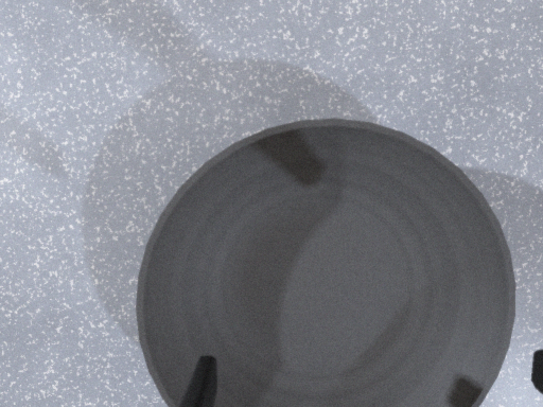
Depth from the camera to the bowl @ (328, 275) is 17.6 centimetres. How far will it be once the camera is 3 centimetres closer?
14.6 centimetres.
